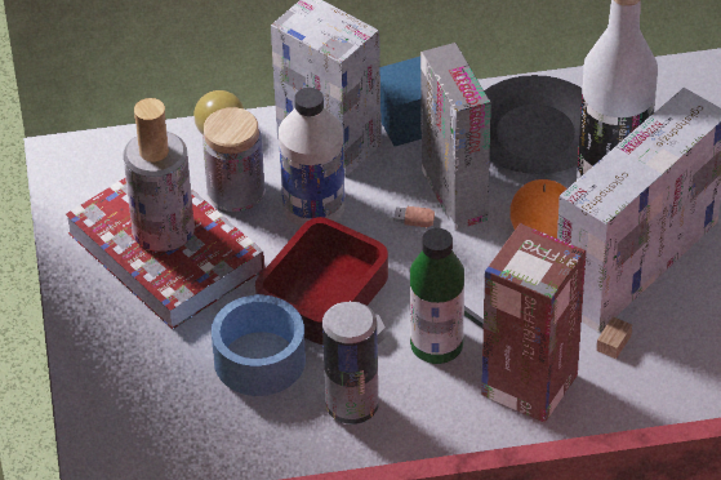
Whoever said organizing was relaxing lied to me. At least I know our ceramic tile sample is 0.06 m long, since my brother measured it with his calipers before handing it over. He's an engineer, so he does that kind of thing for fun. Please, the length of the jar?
Around 0.11 m, longest side.
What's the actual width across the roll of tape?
0.09 m or so.
